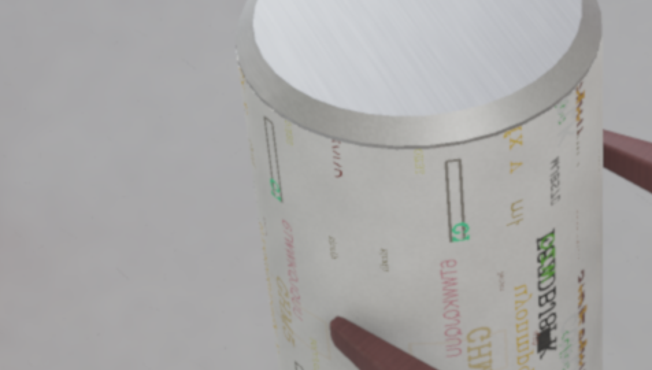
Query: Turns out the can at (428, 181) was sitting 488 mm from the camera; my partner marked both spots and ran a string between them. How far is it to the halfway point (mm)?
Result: 244 mm
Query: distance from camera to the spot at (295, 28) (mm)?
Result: around 507 mm
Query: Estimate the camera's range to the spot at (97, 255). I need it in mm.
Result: around 2581 mm
